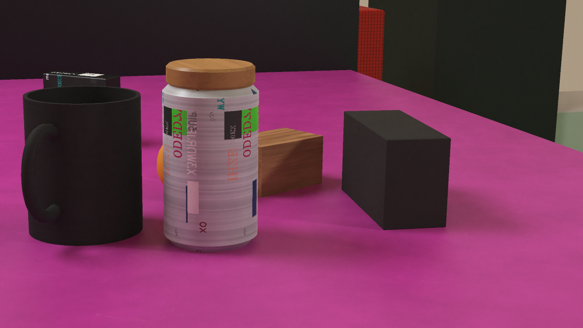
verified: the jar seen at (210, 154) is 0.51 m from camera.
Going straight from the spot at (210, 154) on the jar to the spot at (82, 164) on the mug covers 0.071 m.
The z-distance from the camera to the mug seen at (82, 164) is 0.523 m.
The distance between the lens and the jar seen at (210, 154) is 0.51 m.
